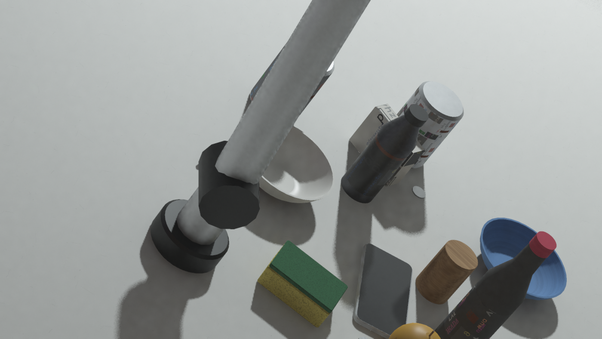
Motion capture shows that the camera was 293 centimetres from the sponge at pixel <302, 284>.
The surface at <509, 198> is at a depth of 338 centimetres.
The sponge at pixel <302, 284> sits 293 centimetres from the camera.
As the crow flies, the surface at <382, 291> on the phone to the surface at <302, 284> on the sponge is 16 centimetres.
